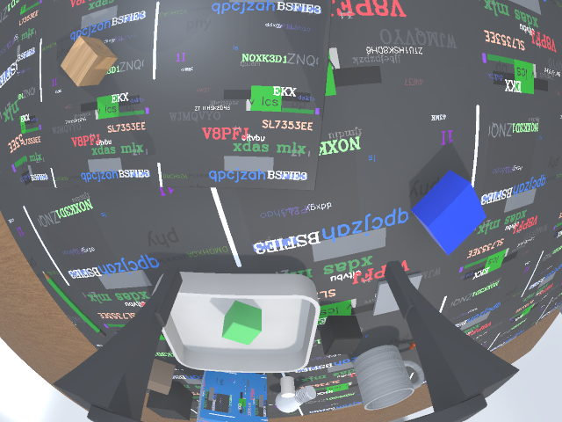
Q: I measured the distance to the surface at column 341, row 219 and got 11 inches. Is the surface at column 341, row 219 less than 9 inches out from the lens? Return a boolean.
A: false
